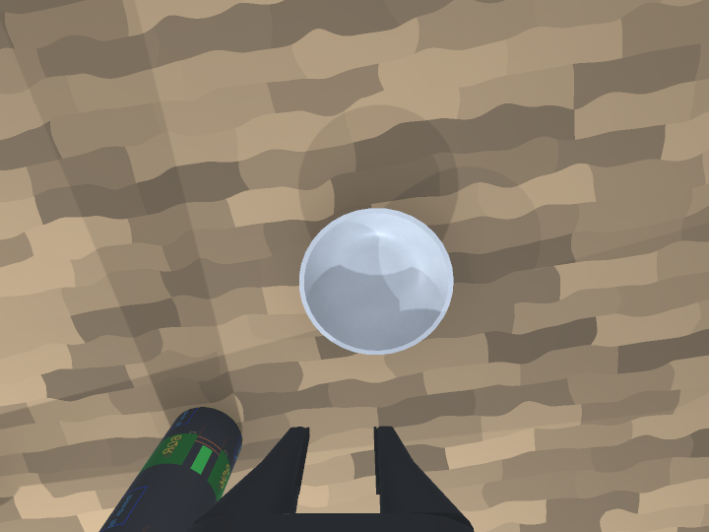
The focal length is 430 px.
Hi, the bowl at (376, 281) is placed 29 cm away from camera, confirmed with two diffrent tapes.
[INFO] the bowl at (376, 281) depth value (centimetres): 29
